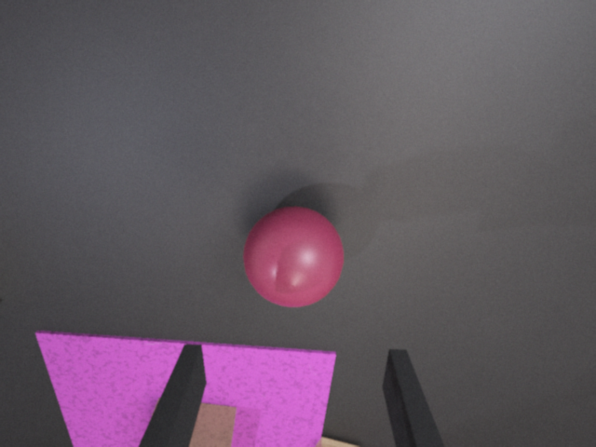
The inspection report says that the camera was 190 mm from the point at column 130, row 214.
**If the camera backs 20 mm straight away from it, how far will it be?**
210 mm

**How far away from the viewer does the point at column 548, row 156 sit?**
172 mm

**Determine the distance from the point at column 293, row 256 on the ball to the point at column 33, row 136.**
134 mm

